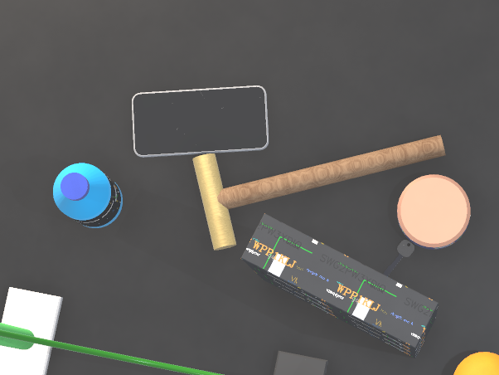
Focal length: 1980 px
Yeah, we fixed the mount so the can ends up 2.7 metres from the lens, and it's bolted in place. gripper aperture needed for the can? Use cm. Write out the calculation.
Distance from the camera ~ 270.0 cm (from the question)
Edge pixels: (397, 211), (470, 211)
Size in the image = 470 - 397 = 73 px
Real size = distance from the camera * size in the image / focal length = 270.0 * 73 / 1980 = 10.0 cm
